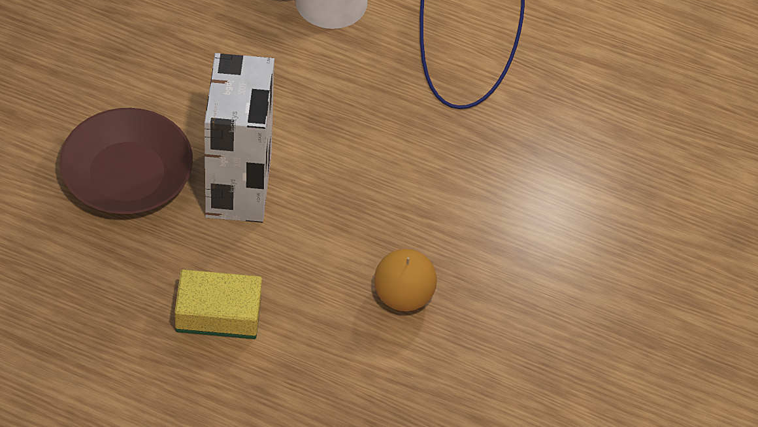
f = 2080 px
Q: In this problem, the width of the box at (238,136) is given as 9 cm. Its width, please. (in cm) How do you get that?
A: Real size ≈ 9.0 cm (given)
So the width is 9.0 cm.
